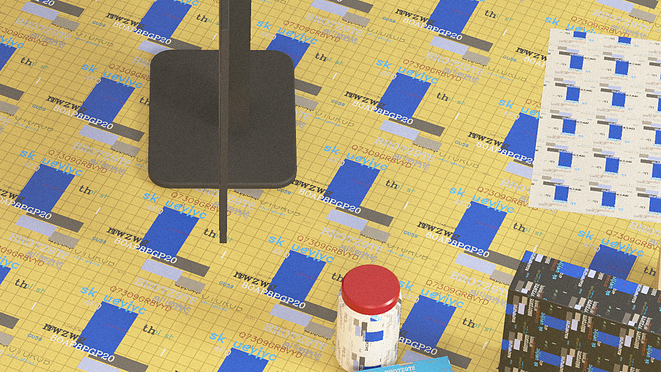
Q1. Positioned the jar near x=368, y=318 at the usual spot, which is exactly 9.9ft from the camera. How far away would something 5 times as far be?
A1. Going by the figure you gave, it's 49.5ft.

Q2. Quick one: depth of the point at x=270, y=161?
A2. The range from the camera to the point at x=270, y=161 is 10.8ft.

